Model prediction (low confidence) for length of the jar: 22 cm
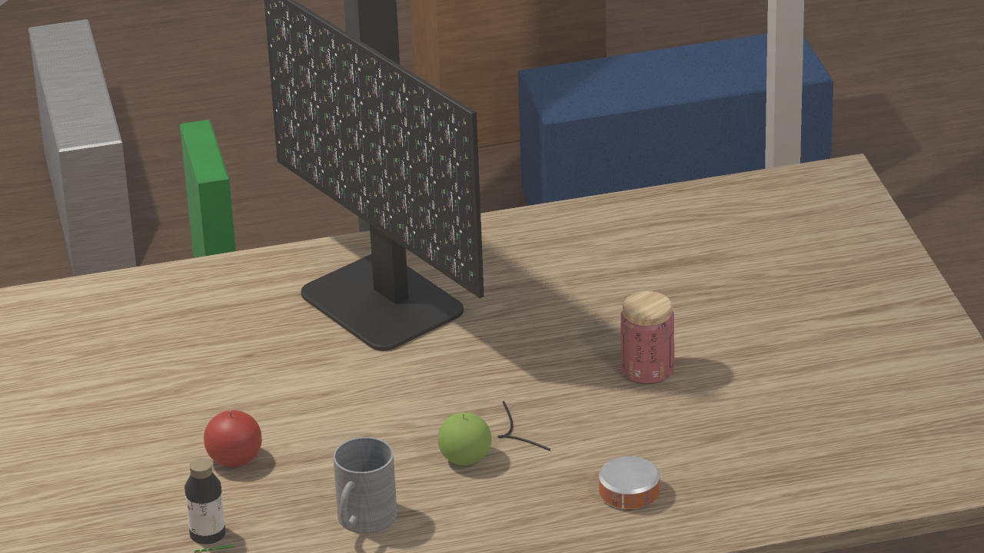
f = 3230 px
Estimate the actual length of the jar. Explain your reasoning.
Depth ≈ 469.8 cm
Opposite edges: (647, 291), (647, 383)
Size in the image = 383 - 291 = 92 px
True size = depth * size in the image / focal length = 469.8 * 92 / 3230 = 13.4 cm
